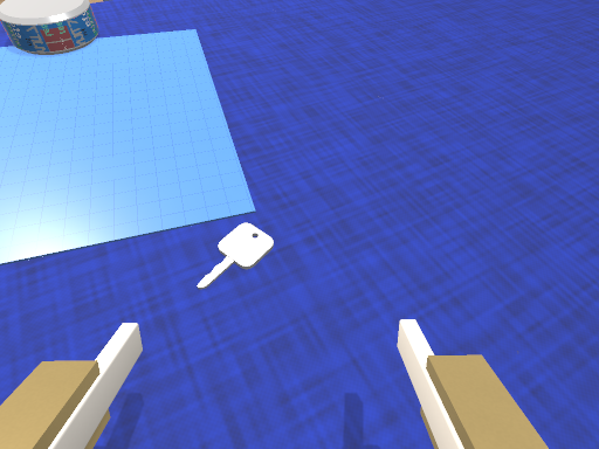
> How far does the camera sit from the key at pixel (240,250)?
About 22.8 cm.
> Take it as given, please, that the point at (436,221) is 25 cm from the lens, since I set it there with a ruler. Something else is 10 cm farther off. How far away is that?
35 cm.
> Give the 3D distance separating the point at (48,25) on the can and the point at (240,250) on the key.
About 31.5 cm.
